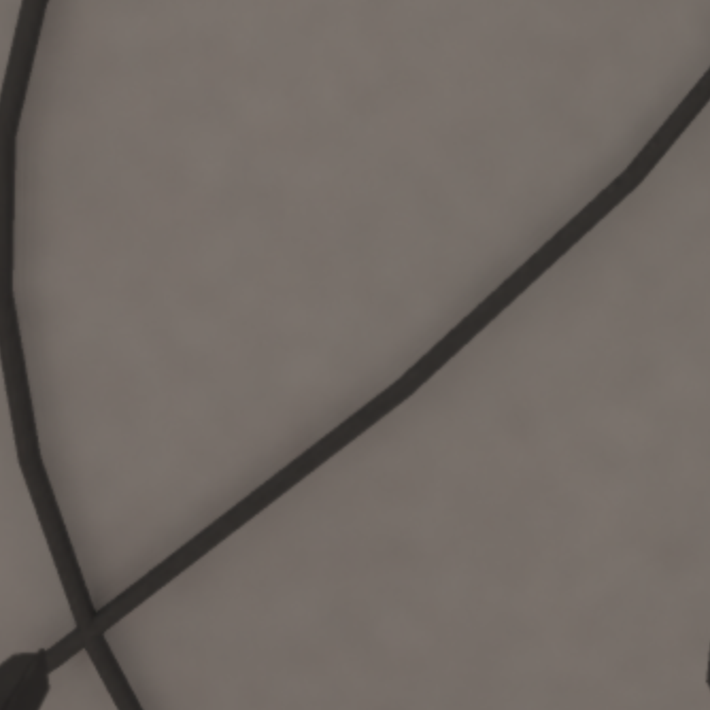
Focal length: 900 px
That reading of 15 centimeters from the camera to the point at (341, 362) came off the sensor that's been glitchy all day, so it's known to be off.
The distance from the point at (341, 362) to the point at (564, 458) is 4.6 centimeters.
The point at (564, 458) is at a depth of 16.8 centimeters.
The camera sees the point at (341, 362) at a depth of 16.1 centimeters.
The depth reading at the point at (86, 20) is 14.7 centimeters.
